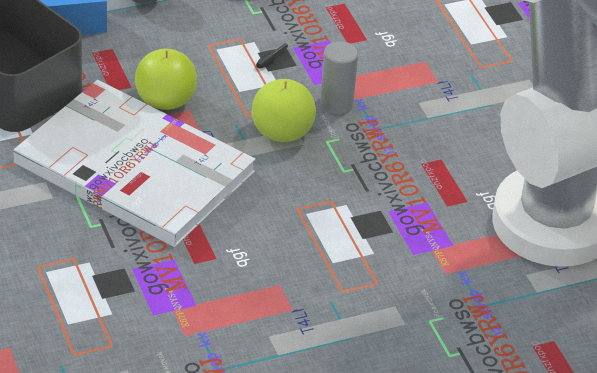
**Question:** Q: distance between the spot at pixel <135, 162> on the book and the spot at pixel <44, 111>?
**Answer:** 0.14 metres

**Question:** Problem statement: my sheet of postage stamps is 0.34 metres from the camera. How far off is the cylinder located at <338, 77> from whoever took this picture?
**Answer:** 2.71 metres

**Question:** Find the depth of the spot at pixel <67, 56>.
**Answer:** 2.69 metres

